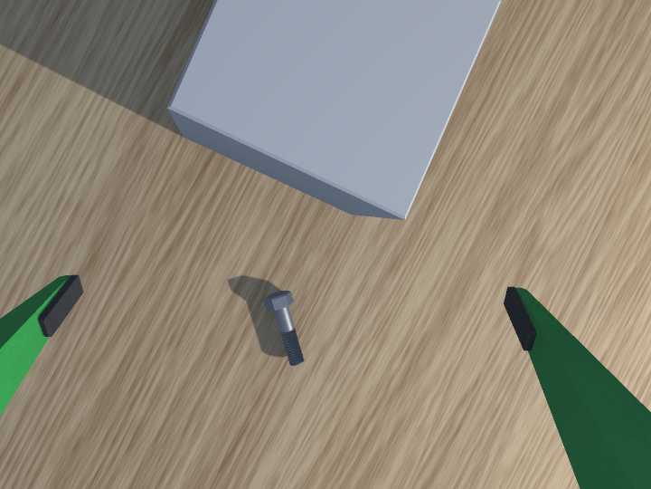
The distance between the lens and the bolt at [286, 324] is 191 millimetres.
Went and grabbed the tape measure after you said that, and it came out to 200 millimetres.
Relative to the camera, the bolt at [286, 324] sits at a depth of 200 millimetres.
